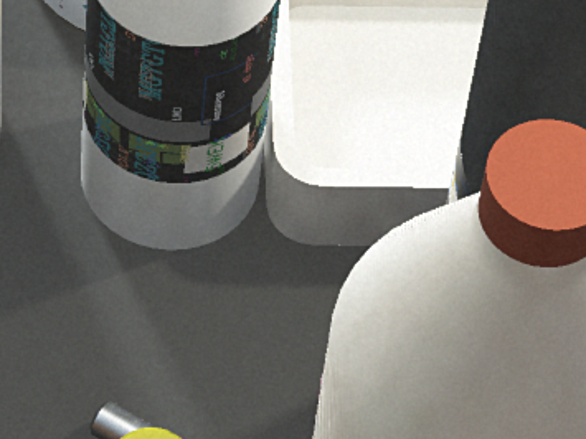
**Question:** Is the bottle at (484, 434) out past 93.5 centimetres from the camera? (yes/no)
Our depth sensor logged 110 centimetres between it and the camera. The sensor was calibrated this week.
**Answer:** yes

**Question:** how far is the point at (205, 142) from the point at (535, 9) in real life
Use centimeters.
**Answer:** 29.2 centimetres

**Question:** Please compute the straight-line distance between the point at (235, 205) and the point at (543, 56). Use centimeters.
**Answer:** 34.6 centimetres

